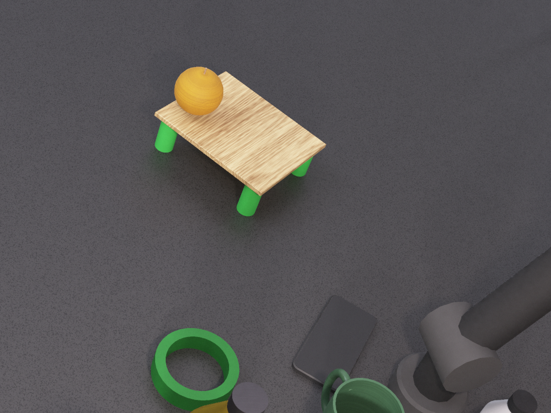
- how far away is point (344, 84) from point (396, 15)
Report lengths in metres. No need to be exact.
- ~0.28 m
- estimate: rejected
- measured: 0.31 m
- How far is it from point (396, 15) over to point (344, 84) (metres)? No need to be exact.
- It comes to 0.31 m.
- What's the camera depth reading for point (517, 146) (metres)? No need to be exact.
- The depth is 1.89 m.
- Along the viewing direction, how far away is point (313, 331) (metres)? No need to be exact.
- That's 1.41 m.
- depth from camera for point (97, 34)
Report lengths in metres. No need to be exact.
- 1.75 m from the camera.
